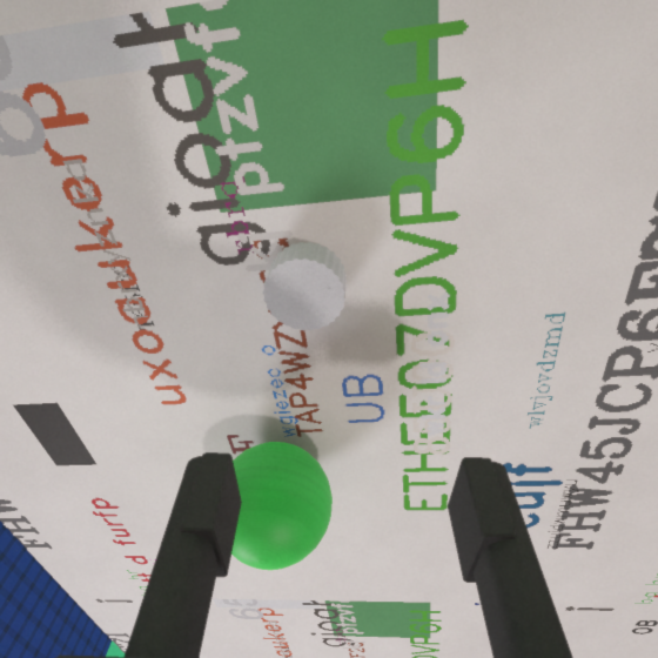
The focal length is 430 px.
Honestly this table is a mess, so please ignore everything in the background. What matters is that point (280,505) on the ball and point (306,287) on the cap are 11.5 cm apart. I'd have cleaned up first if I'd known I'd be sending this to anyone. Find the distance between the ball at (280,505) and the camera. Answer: The depth of the ball at (280,505) is 22.3 cm.
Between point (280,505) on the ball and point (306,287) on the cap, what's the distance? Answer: A string stretched from point (280,505) on the ball to point (306,287) on the cap would measure 11.5 cm.
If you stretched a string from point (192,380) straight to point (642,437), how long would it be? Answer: The distance from point (192,380) to point (642,437) is 26.4 cm.
